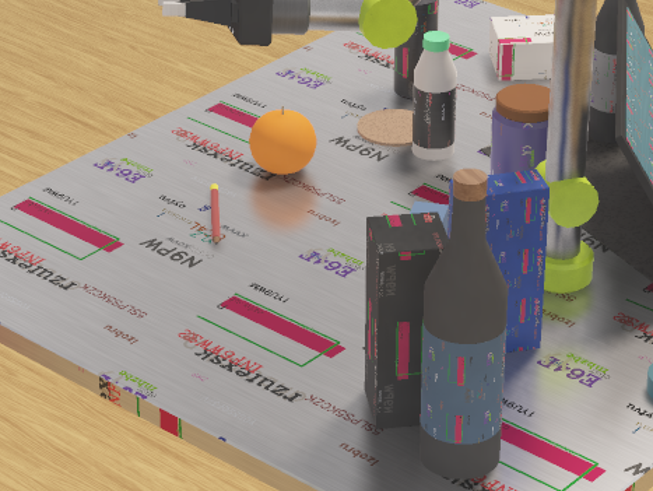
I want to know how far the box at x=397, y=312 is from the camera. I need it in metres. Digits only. 2.1
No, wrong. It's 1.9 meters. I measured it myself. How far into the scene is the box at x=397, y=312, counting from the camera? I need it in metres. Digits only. 1.9
